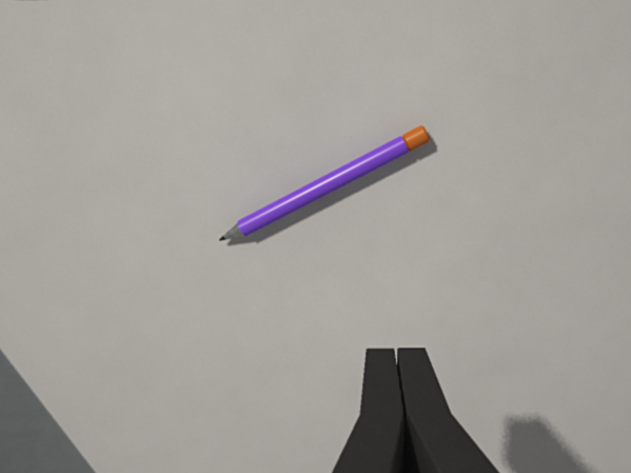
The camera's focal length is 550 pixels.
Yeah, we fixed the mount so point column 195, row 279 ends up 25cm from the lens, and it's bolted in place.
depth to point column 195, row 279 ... 25cm.
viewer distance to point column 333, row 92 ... 22.3cm.
